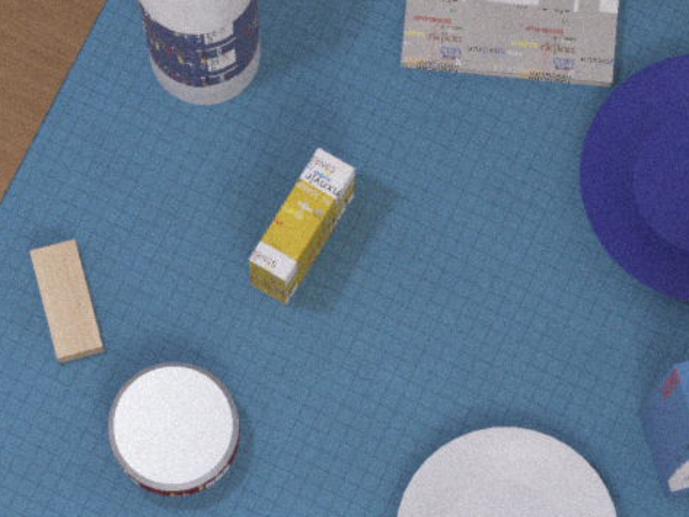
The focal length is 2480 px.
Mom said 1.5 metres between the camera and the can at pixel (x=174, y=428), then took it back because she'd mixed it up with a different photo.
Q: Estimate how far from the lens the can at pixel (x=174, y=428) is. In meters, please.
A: Its depth is about 1.6 meters.
